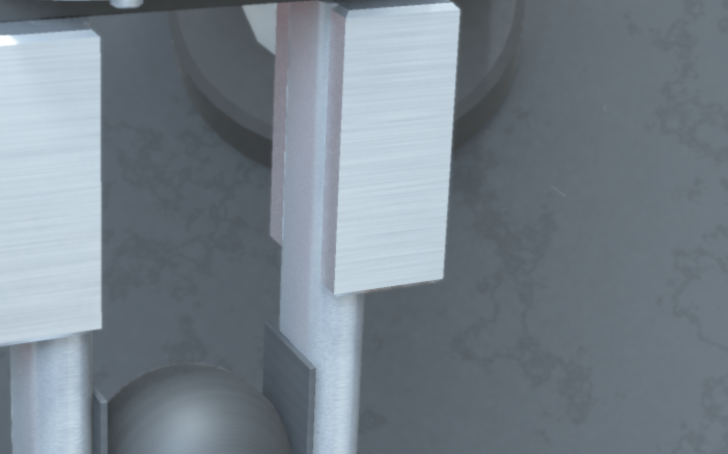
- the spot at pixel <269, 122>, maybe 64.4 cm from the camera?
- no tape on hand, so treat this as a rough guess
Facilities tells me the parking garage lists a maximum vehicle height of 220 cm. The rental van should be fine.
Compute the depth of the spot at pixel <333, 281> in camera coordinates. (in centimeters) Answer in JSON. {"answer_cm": 31.4}
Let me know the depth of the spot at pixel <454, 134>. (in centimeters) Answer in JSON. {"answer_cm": 74}
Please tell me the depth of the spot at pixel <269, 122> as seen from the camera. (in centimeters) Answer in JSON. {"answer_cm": 72.5}
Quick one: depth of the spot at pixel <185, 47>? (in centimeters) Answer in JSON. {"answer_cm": 74}
